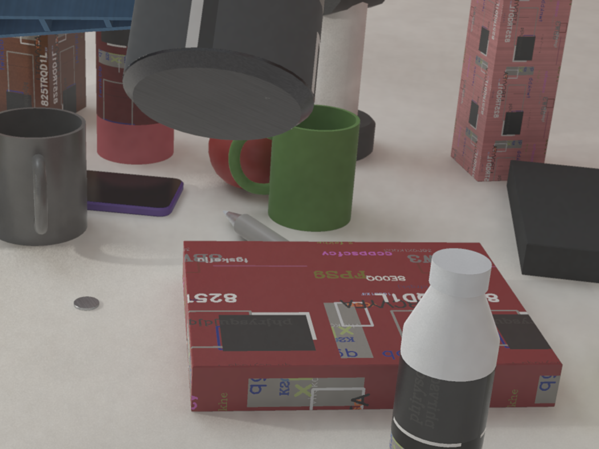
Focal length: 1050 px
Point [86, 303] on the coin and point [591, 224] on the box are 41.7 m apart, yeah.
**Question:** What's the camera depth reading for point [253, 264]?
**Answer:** 75.2cm

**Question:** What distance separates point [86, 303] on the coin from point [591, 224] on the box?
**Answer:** 41.7 m can't be right. It looks like about 41.7cm.

